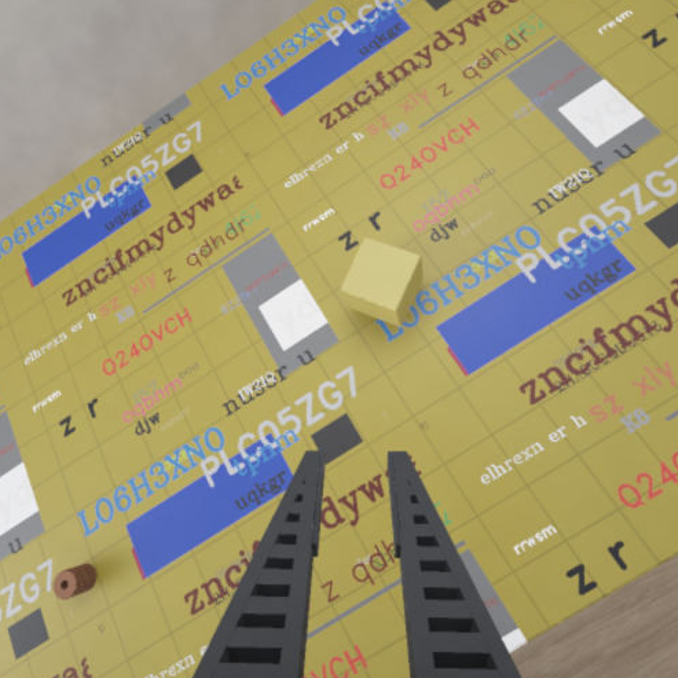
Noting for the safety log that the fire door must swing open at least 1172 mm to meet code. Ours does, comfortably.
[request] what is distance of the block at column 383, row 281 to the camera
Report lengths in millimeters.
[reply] 303 mm
